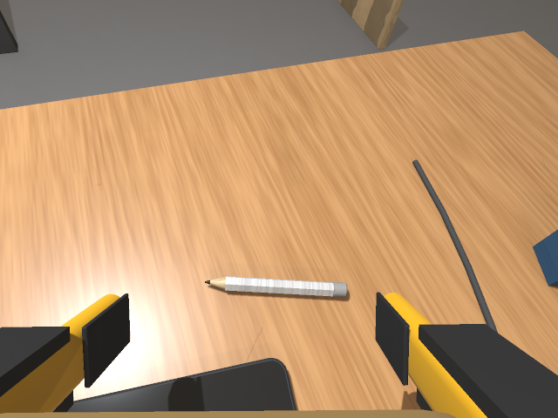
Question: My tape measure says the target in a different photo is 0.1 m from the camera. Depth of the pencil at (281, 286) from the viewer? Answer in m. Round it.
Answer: 0.25 m

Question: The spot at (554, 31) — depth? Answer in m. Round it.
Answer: 1.85 m

